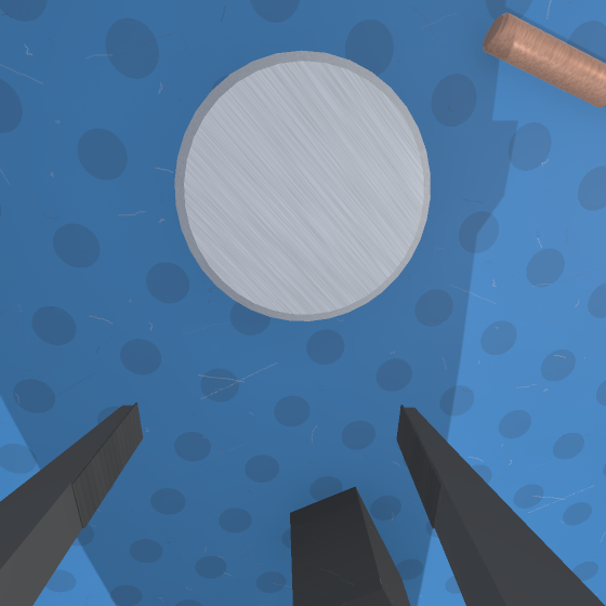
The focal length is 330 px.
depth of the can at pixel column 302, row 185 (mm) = 103
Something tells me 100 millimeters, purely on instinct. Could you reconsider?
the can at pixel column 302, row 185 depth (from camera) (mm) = 103
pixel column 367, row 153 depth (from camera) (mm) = 102
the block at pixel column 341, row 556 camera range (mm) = 154
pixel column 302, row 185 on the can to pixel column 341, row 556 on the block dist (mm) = 166
